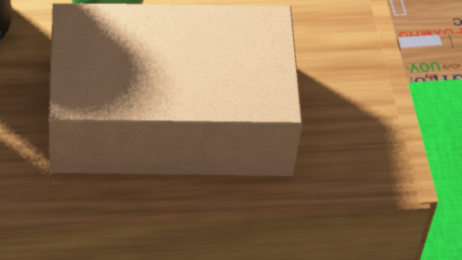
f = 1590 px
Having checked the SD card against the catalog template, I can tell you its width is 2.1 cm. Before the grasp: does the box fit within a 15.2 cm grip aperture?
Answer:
yes
